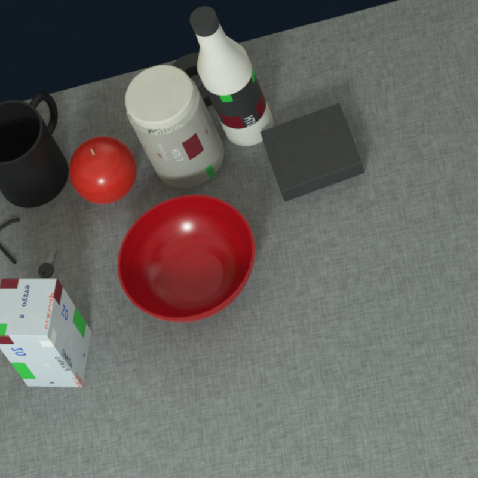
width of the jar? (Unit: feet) Something like 0.3 ft.
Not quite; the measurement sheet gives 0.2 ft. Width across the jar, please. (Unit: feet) I'll go with the given 0.2 ft.
